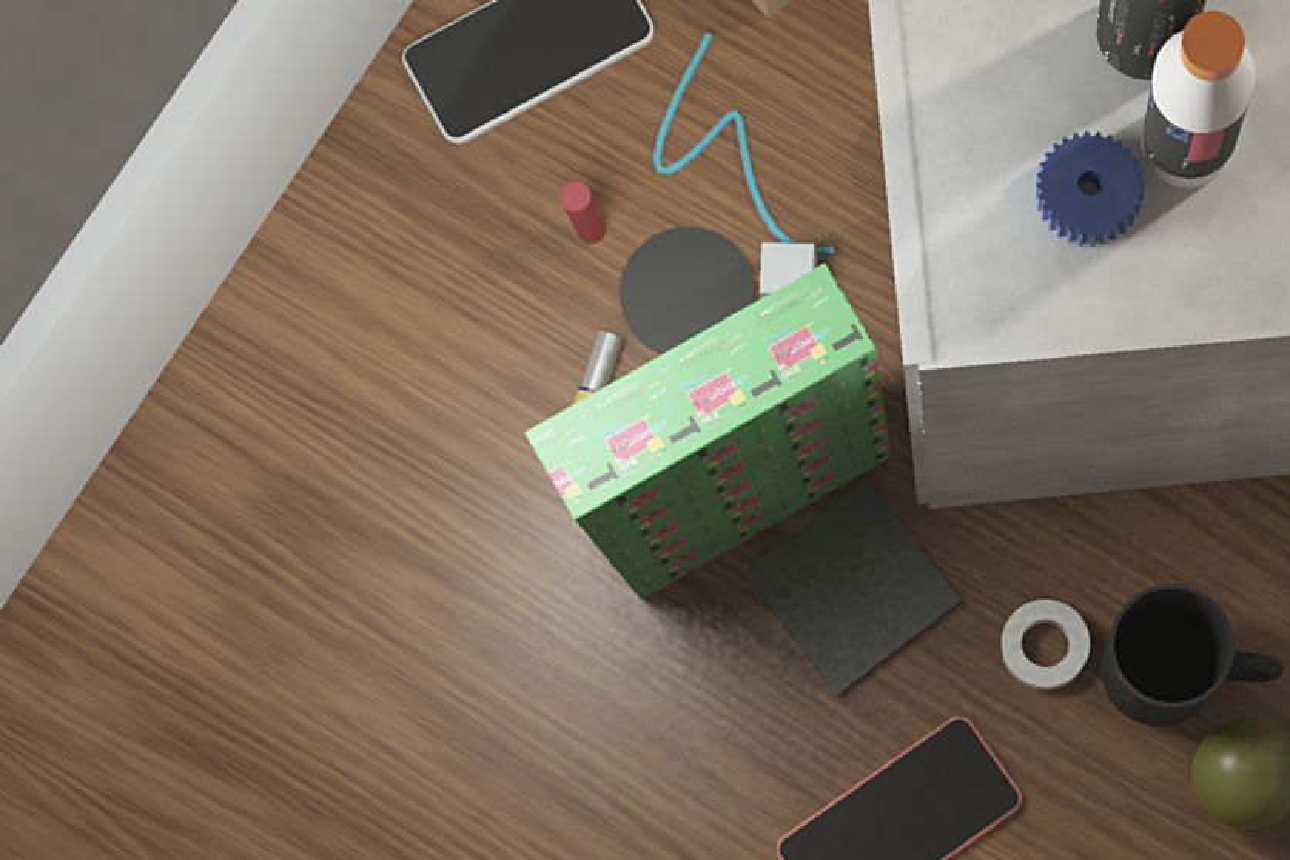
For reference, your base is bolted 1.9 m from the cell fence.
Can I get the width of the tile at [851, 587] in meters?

0.1 m

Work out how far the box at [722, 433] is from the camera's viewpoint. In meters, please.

1.44 m

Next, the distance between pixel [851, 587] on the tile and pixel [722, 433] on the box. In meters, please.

0.29 m

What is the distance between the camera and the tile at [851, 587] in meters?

1.71 m

